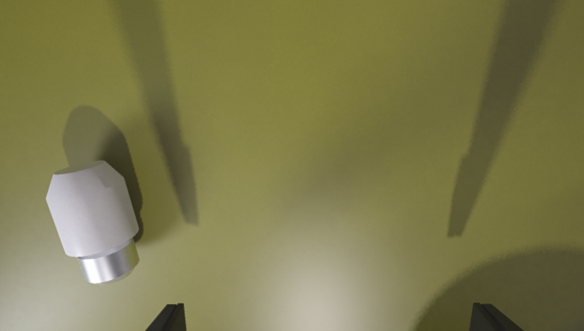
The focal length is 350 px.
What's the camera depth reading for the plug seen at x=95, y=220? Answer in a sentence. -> The z-distance from the camera to the plug seen at x=95, y=220 is 10.8 cm.
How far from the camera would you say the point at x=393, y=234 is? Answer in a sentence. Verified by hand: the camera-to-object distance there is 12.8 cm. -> Measured from the camera, the point at x=393, y=234 is 12.8 cm away.
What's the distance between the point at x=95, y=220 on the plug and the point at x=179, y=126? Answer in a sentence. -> Taking depth into account, the point at x=95, y=220 on the plug and the point at x=179, y=126 are 4 cm apart.
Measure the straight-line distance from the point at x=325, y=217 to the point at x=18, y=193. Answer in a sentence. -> A string stretched from the point at x=325, y=217 to the point at x=18, y=193 would measure 11.5 cm.
